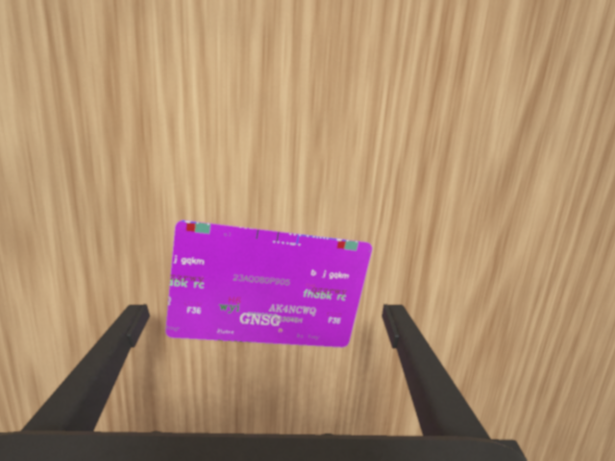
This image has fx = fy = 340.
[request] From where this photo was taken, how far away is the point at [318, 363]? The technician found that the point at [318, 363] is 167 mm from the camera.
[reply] 167 mm
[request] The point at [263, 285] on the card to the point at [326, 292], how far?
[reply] about 29 mm
